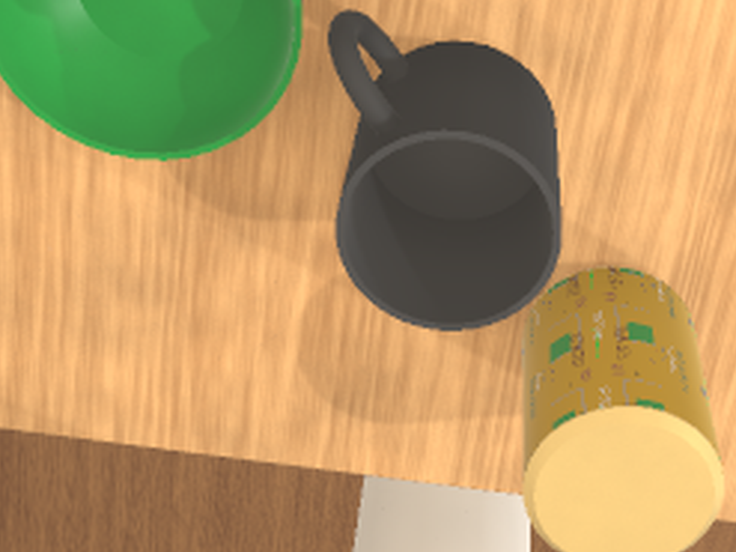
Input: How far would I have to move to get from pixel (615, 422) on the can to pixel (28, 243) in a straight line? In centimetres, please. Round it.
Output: 26cm
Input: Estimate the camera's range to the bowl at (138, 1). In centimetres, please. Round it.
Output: 56cm
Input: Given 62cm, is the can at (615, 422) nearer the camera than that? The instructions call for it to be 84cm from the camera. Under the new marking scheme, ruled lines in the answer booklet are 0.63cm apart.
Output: Yes
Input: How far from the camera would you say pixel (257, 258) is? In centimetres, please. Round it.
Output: 62cm
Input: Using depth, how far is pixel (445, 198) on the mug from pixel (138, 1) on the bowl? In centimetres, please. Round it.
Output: 14cm
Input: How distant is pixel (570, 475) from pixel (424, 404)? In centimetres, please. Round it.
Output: 13cm
